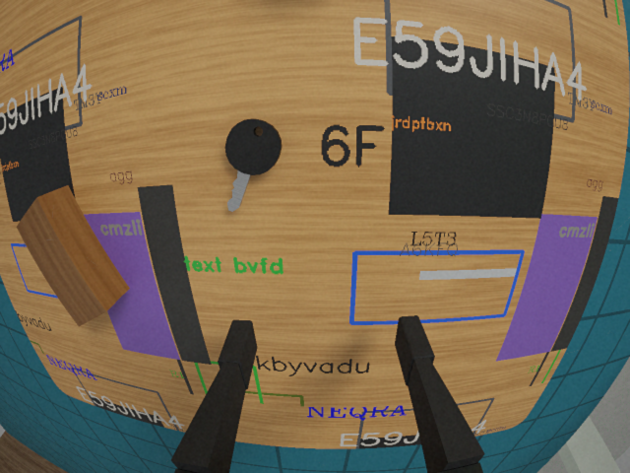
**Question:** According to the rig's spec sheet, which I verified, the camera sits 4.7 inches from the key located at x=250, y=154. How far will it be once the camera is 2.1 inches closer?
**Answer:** 2.6 inches.

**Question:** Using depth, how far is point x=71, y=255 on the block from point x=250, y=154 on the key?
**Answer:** 4.2 inches.

